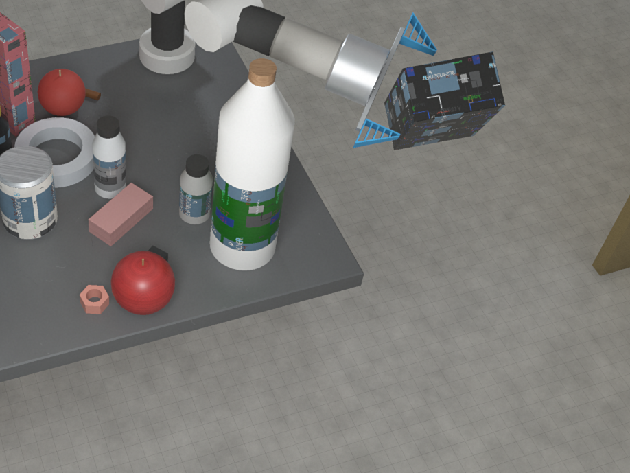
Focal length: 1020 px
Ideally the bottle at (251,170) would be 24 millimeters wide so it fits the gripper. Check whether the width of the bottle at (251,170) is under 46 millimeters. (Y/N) N.
